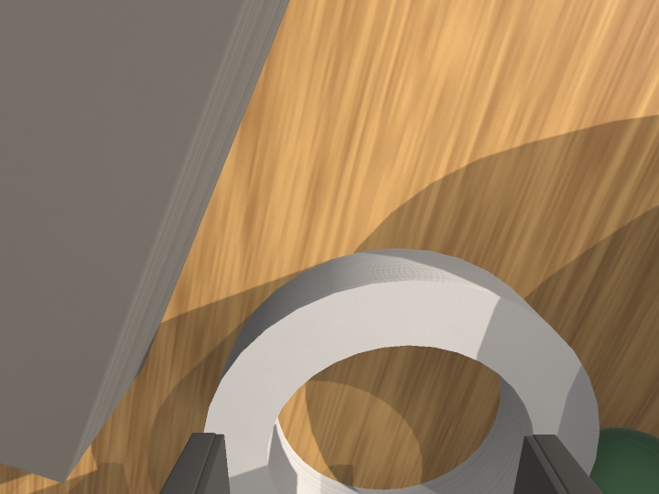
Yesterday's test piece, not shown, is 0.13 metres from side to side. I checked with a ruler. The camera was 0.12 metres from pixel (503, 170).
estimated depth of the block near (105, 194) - 0.08 metres
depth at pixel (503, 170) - 0.12 metres
